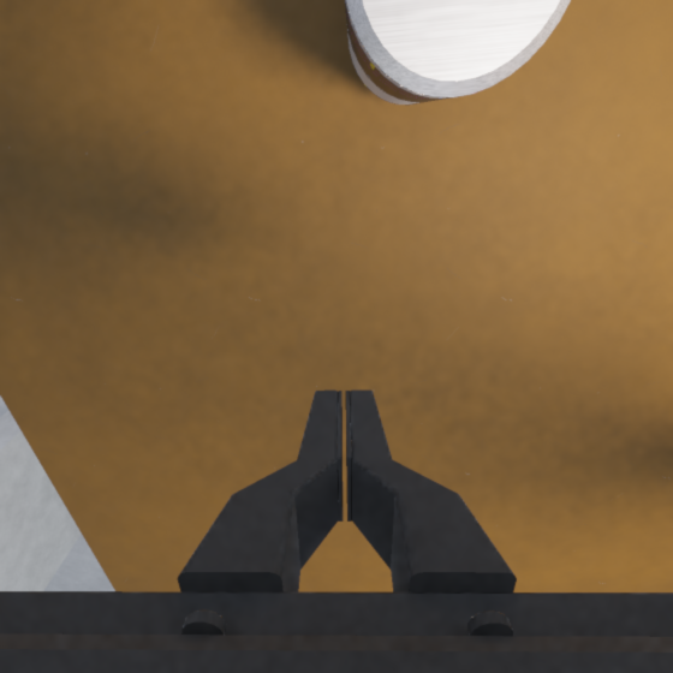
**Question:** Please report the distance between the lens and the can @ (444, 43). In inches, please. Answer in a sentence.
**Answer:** Seen from the camera, the can @ (444, 43) lies at a depth of 4.3 inches.

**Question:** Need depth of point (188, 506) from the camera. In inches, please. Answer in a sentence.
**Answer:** Seen from the camera, point (188, 506) lies at a depth of 16.5 inches.

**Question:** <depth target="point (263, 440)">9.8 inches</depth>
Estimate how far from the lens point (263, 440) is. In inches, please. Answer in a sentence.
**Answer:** The camera sees point (263, 440) at a depth of 9.8 inches.

